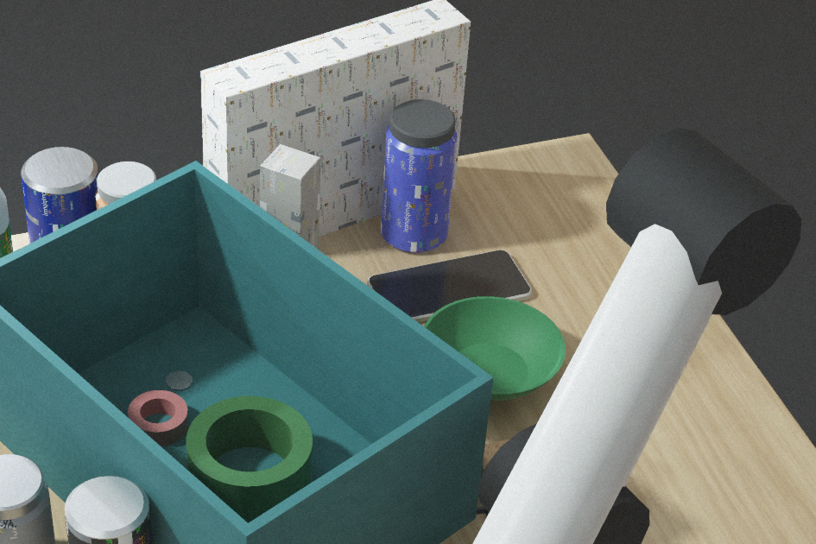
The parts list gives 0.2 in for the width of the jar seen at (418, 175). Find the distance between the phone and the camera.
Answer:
5.7 feet from the camera.
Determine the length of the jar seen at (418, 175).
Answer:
Roughly 0.5 feet.
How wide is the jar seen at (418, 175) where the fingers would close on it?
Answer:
That 0.2 in doesn't fit this picture. I'd estimate 0.2 feet.
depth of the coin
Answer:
5.4 feet from the camera.
